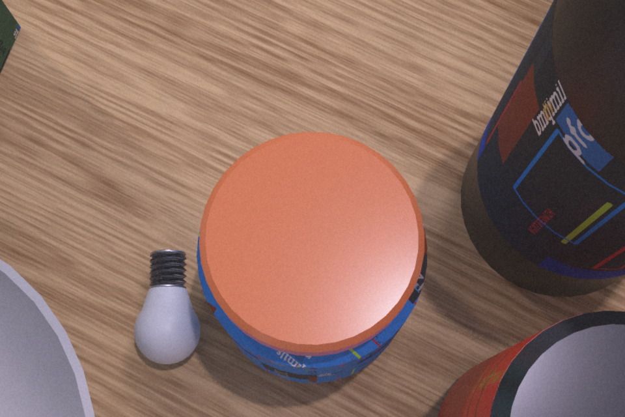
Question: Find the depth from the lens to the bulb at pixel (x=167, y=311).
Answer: 343 millimeters

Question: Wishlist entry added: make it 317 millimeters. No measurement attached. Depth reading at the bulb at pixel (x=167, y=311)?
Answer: 343 millimeters

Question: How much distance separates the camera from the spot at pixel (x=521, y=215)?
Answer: 302 millimeters

